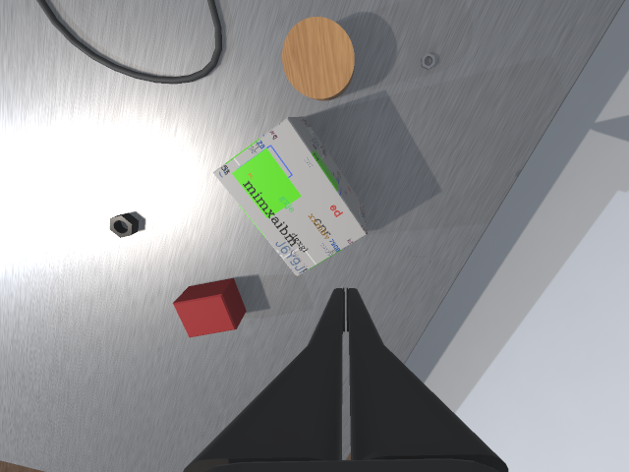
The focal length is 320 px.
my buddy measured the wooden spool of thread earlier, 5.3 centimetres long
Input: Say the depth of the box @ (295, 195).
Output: It's roughly 21.4 centimetres from the lens.
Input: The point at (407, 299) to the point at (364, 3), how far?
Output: I'd say 25.9 centimetres.
